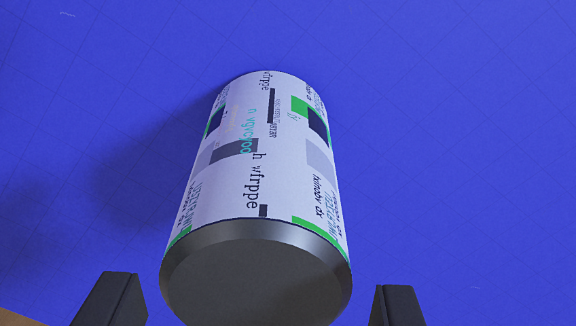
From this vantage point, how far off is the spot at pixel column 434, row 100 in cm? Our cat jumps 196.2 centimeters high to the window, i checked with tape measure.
About 23 centimeters.
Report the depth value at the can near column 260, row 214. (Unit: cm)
About 12.4 centimeters from the camera.
